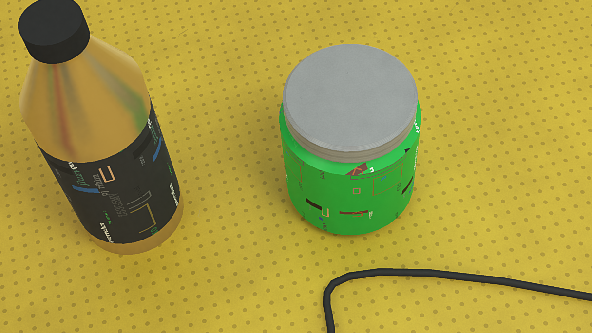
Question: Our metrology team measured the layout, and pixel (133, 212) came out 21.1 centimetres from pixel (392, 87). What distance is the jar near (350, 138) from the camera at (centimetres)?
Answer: 58.2 cm

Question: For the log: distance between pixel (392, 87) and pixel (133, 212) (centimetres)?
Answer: 21.1 cm

